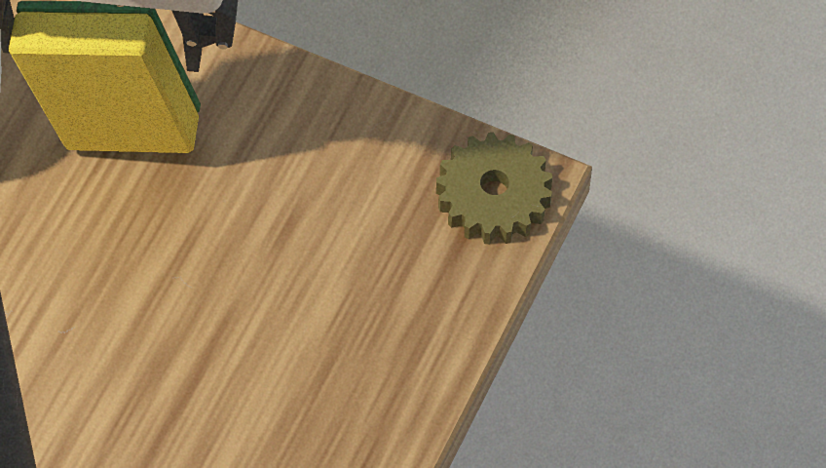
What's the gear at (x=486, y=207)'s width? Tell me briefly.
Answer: That'd be about 0.06 m.
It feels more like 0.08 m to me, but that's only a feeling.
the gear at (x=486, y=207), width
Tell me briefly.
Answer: It measures about 0.06 m.
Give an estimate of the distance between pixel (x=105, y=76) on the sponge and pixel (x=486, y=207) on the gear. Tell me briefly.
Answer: Just about 0.21 m.
